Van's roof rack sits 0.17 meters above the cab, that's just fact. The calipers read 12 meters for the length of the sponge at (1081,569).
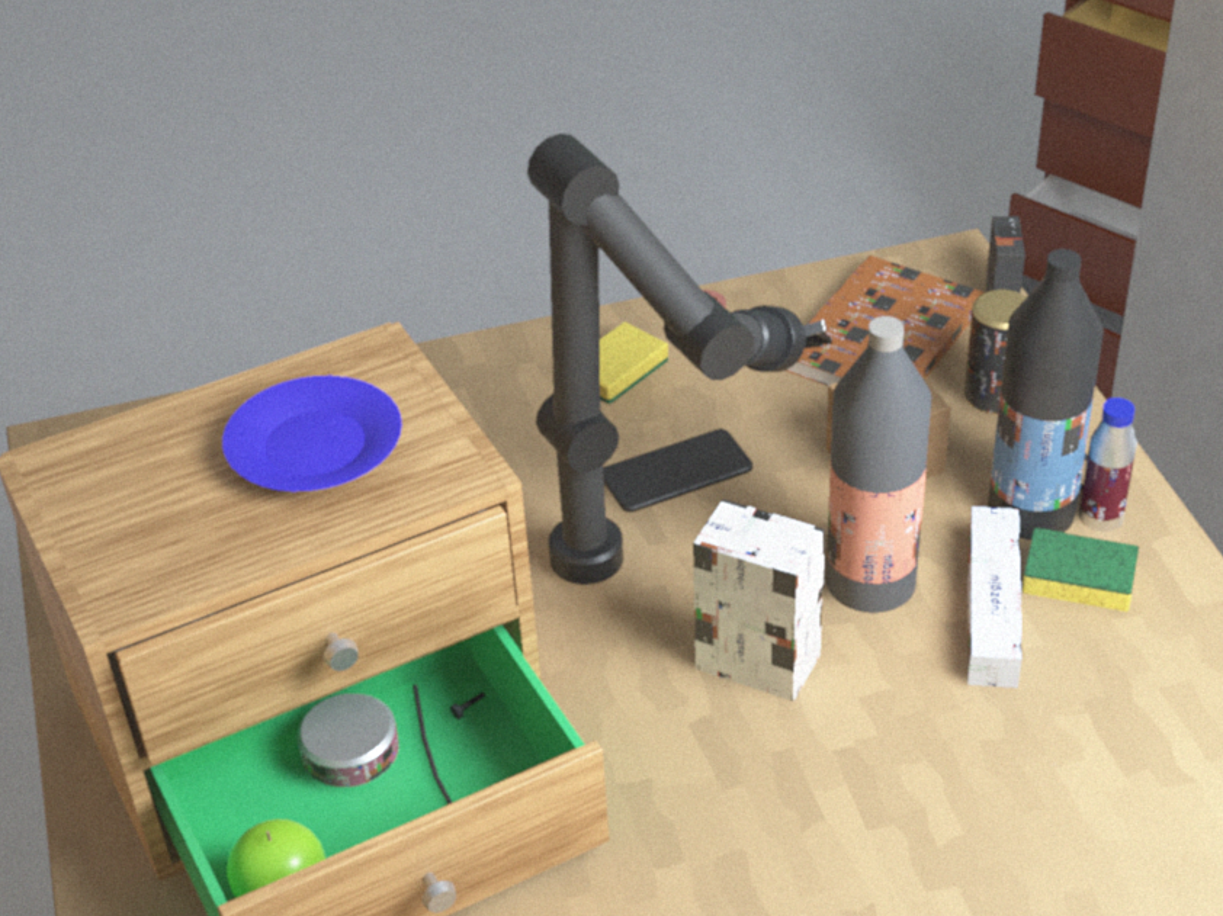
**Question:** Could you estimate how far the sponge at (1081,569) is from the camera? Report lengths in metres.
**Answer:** Somewhere near 1.9 meters.

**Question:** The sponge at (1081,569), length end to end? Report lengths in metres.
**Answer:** 12 meters can't be right. It looks like about 0.1 meters.

